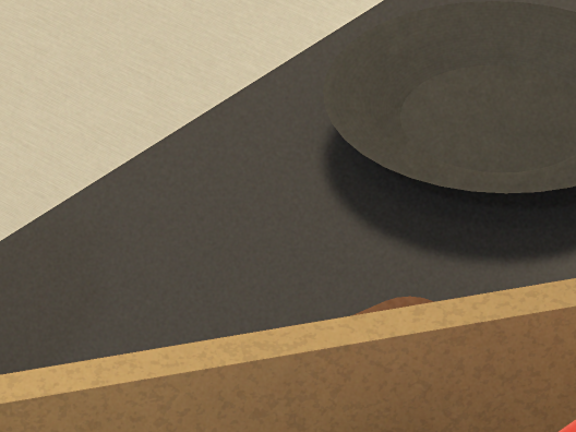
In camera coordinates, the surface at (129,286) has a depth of 791 mm.
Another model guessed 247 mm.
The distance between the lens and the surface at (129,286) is 791 mm.
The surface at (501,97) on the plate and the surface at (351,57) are 63 mm apart.
